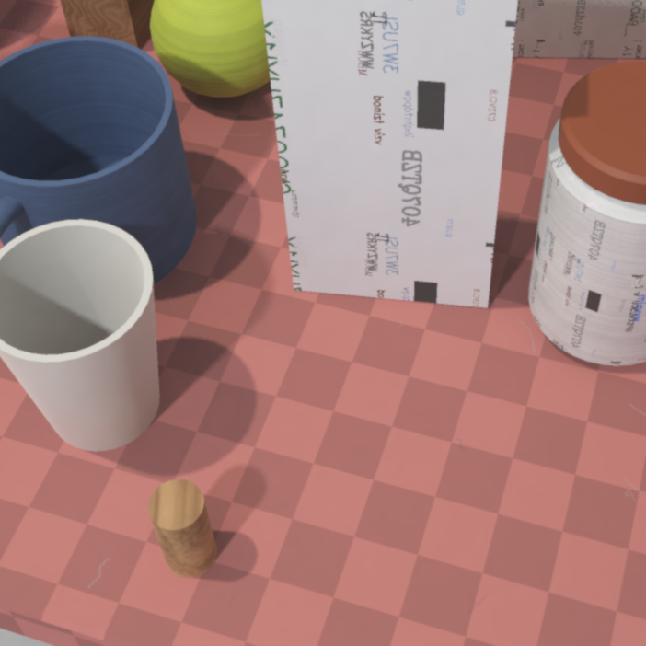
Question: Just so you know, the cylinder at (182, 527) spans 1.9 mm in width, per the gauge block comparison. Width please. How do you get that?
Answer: 1.9 mm can't be right, so I'll go by the picture.
Depth ≈ 43.8 cm
Edge pixels: (157, 536), (208, 520)
Apparent size = √((208 − 157)² + (536 − 520)²) = 53 px
Focal length ≈ 1200 px
Actual size = depth × apparent size ÷ focal length = 43.8 × 53 ÷ 1200 = 1.9 cm
